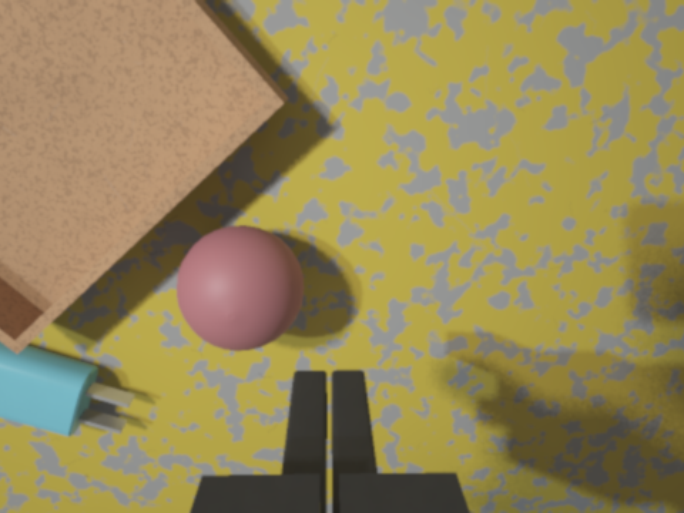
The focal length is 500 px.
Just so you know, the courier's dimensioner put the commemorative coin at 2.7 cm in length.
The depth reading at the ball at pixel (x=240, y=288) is 14.2 cm.
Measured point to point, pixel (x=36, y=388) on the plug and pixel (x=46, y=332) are 2.1 cm apart.
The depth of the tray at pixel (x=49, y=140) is 15.9 cm.
